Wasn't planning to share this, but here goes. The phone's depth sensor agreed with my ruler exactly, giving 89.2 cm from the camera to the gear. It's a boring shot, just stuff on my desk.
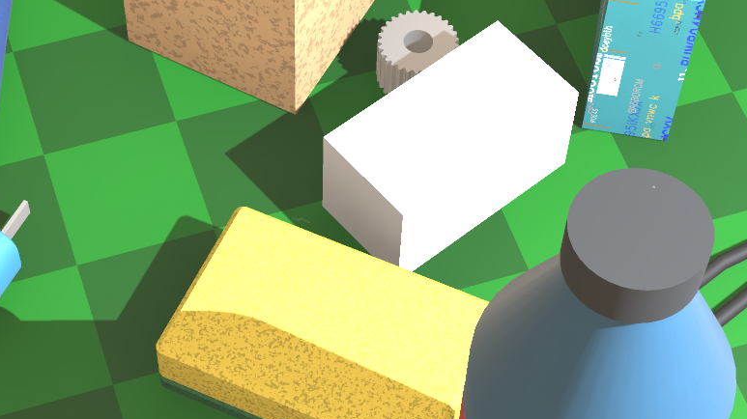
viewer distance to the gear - 89.2 cm
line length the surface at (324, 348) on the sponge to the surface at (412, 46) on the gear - 18.3 cm
